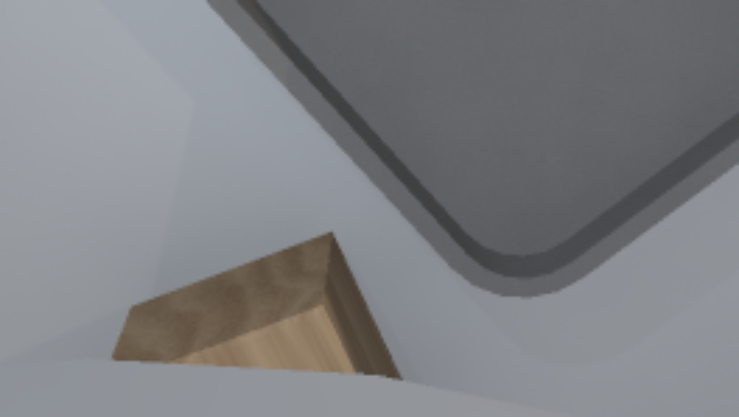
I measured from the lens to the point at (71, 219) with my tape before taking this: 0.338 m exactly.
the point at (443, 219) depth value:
0.325 m
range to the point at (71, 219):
0.338 m
